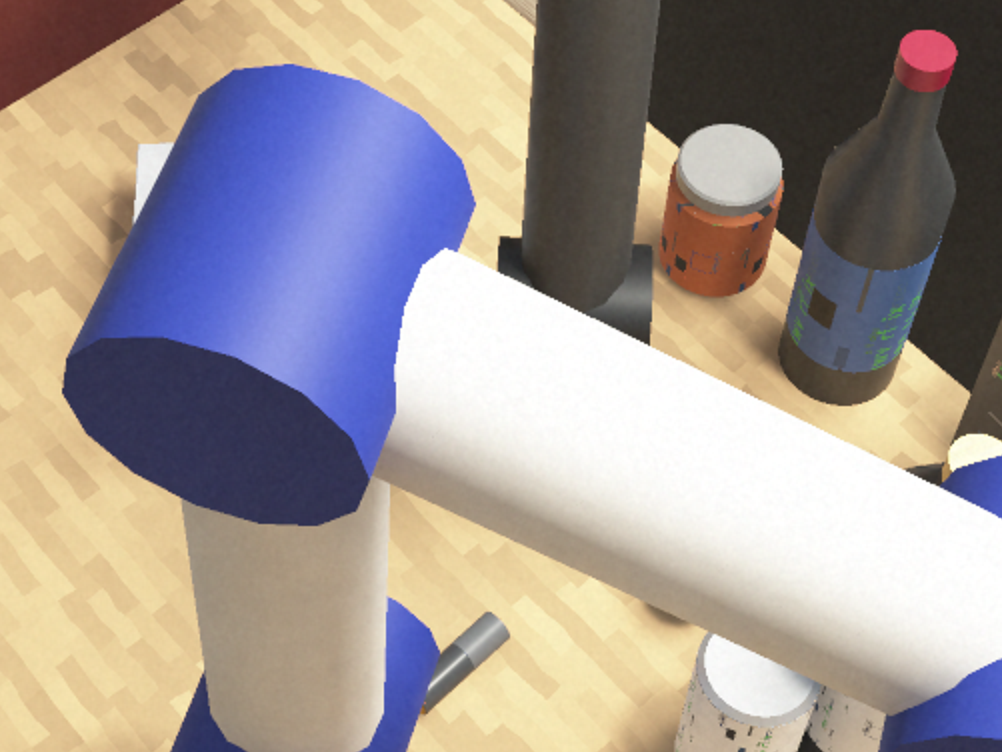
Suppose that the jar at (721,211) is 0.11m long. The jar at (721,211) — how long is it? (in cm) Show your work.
True size: about 11.0 cm (given)
There's nothing to calculate: the length is 11.0 cm.
